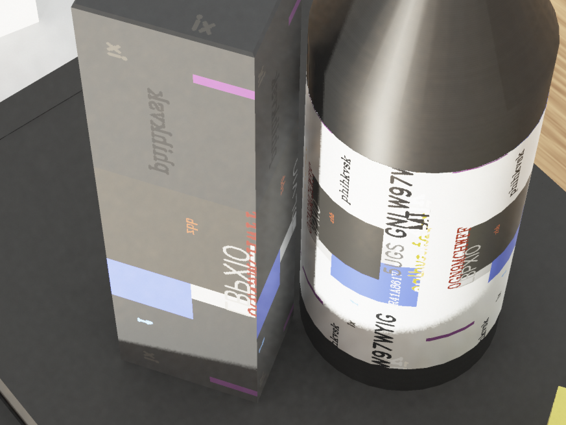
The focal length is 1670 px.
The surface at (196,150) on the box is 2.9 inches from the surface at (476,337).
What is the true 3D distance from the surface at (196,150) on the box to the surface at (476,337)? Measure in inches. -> 2.9
